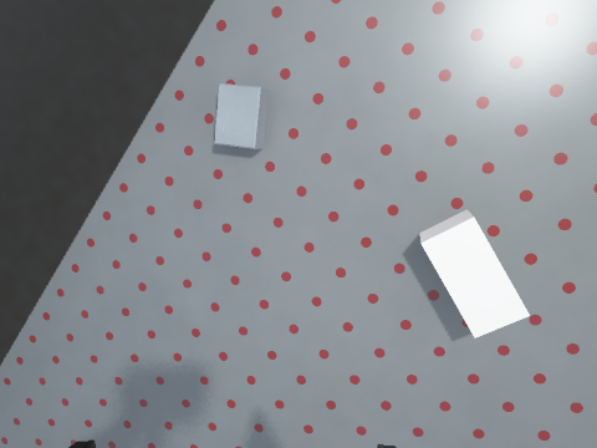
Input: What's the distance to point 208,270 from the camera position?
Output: 42 centimetres
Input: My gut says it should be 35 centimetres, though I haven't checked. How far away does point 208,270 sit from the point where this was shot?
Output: 42 centimetres
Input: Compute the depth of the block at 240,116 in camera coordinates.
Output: 37 centimetres
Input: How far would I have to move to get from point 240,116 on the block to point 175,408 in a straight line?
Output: 29 centimetres
